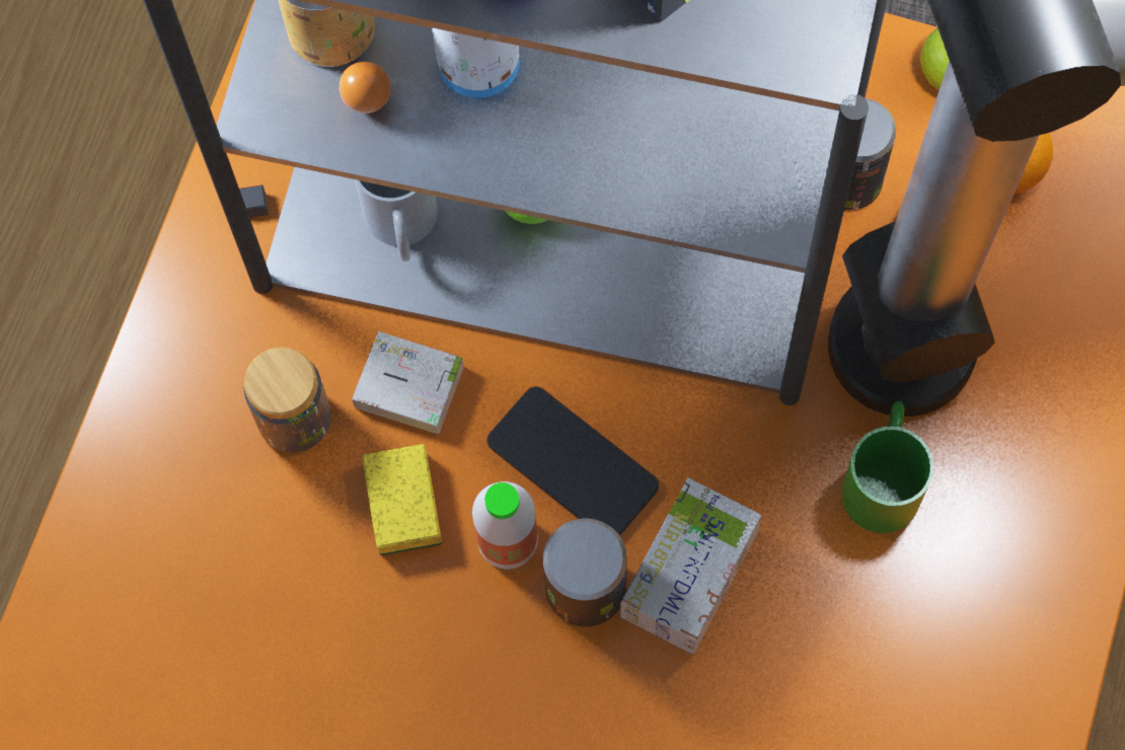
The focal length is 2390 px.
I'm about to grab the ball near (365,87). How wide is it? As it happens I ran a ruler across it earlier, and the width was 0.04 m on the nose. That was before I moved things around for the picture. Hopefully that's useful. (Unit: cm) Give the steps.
Physical span ≈ 4.0 cm (your figure)
Answer: 4.0 cm
